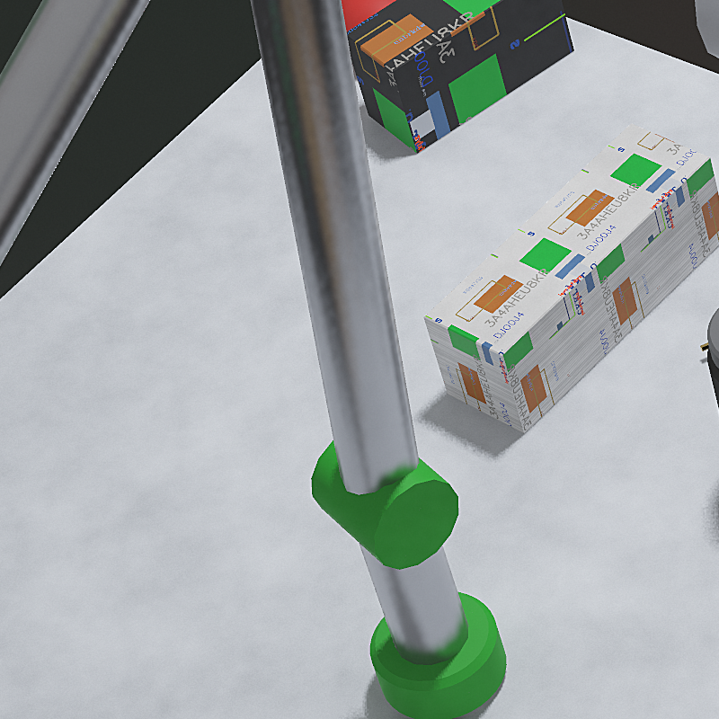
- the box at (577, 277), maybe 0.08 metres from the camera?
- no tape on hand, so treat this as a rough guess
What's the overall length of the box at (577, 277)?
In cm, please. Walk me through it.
Depth ≈ 226.6 cm
Edge pixels: (452, 396), (702, 154)
Span in pixels = √((702 - 452)² + (396 - 154)²) = 348 px
Focal length ≈ 3680 px
Real span = depth × span in pixels / focal length = 226.6 × 348 / 3680 = 21.4 cm
